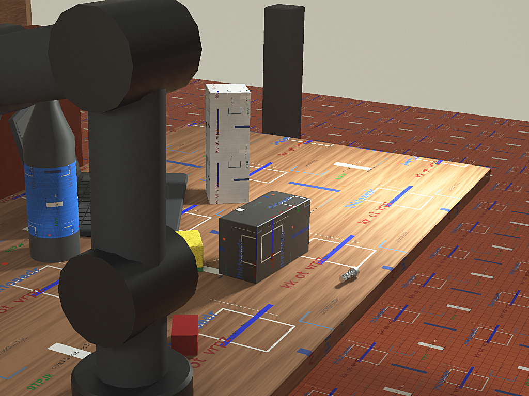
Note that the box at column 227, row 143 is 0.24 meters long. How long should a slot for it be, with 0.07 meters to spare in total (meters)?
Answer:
That comes to 0.31 meters.
